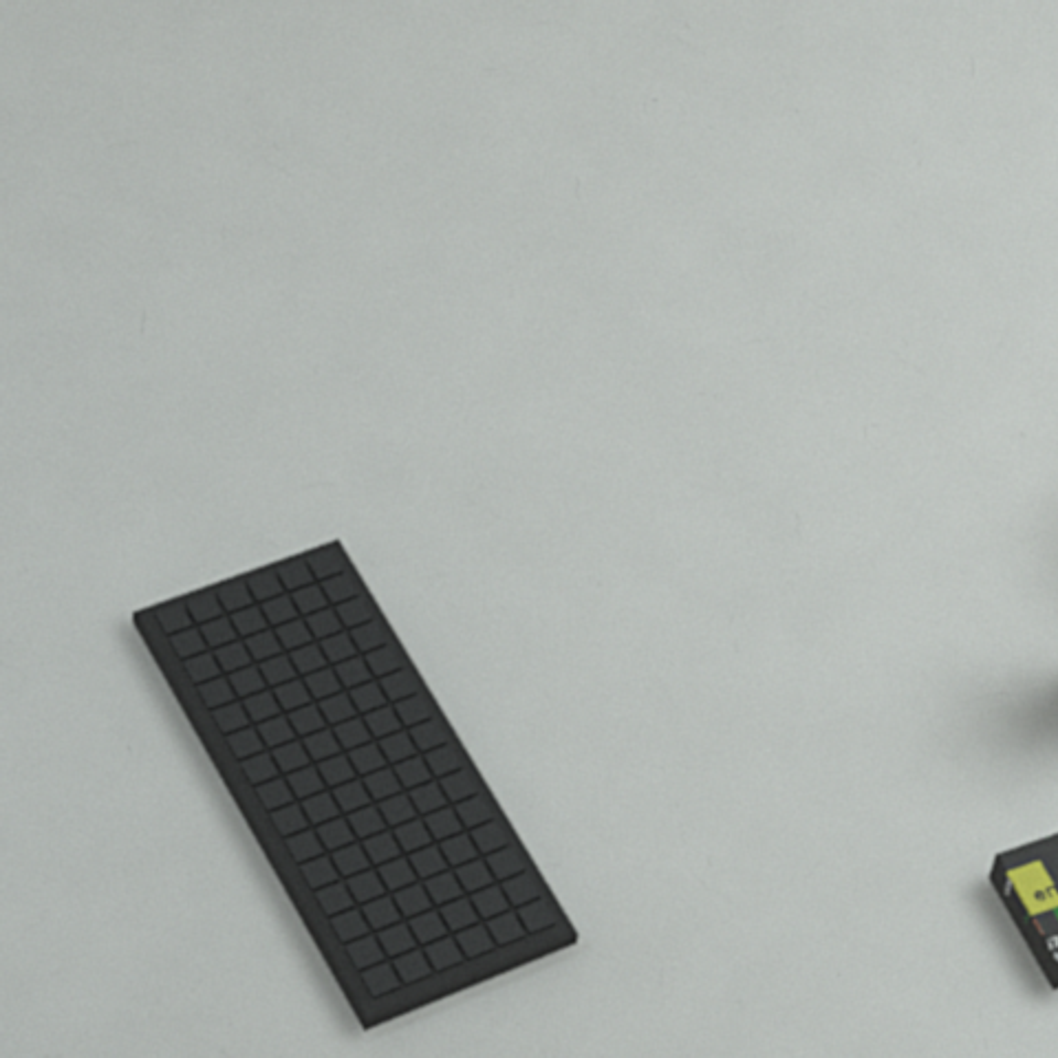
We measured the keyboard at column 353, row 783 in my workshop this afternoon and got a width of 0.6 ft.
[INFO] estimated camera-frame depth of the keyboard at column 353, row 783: 10.4 ft
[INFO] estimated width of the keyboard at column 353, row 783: 0.6 ft
